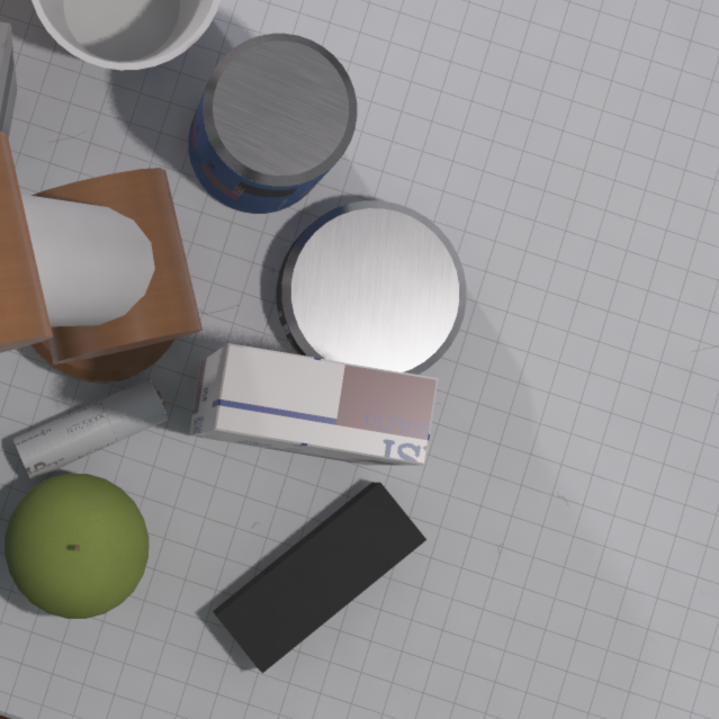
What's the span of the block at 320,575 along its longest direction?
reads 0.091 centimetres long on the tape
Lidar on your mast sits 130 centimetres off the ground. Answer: It looks closer to 9.6 centimetres, so I'd double-check that 0.091 centimetres.
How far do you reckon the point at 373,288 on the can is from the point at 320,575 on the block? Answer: approx 13.3 centimetres
